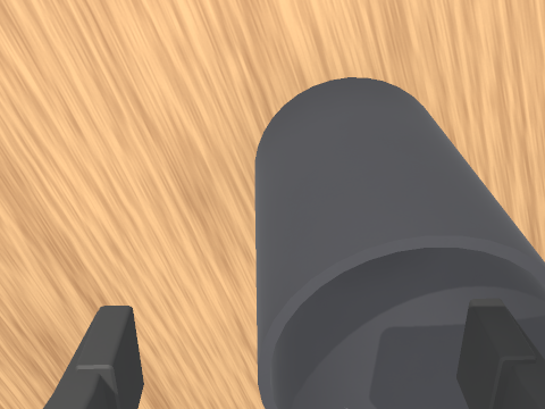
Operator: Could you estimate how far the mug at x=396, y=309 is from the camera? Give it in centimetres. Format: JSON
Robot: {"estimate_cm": 21.4}
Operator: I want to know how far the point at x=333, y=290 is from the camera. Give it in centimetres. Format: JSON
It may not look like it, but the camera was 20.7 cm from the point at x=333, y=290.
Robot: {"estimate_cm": 20.7}
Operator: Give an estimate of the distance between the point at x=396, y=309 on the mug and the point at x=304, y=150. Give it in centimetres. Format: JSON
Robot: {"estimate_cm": 6.8}
